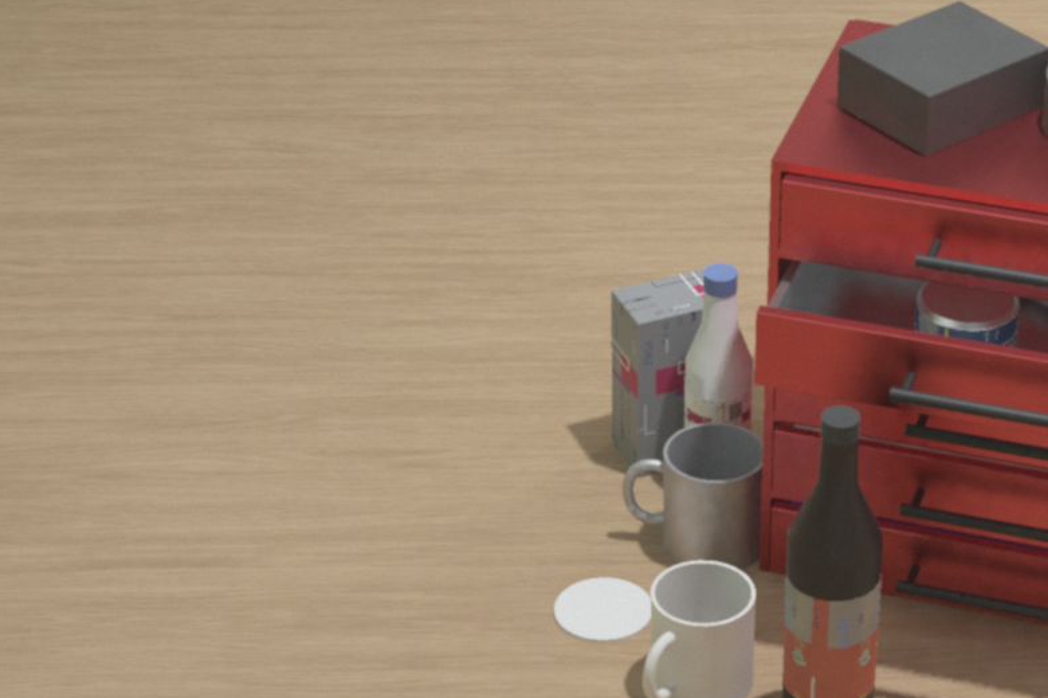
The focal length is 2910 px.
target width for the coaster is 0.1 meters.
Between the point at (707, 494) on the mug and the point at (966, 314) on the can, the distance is 0.29 meters.
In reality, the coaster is 0.08 meters wide.
